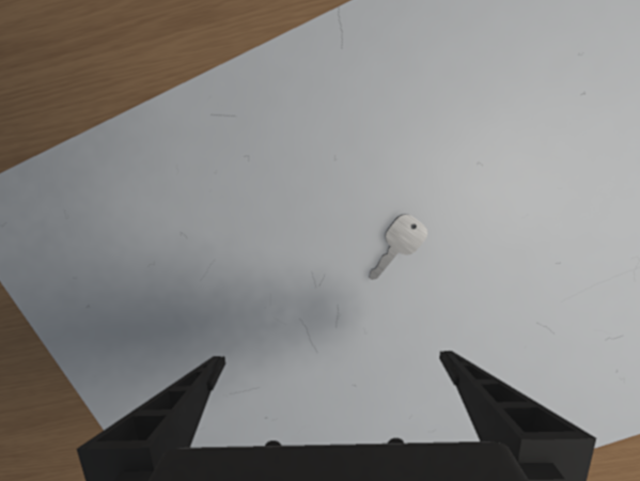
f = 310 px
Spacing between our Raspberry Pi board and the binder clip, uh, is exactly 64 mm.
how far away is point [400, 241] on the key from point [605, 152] 143 mm
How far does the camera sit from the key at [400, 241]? 213 mm
